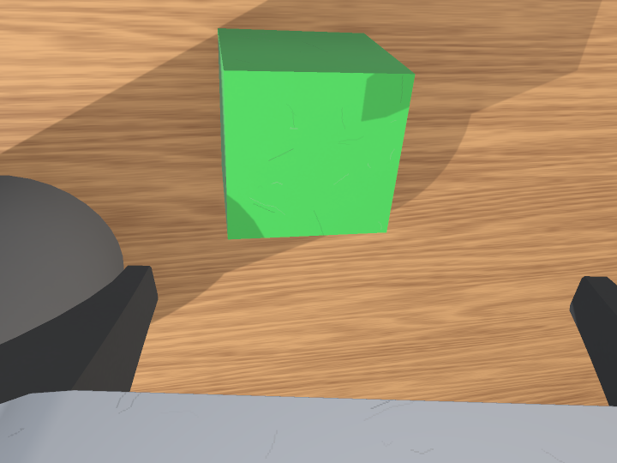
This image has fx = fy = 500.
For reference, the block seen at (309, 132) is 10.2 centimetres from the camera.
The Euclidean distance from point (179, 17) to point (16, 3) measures 3.6 centimetres.
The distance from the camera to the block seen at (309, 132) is 10.2 centimetres.
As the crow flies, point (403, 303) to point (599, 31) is 10.6 centimetres.
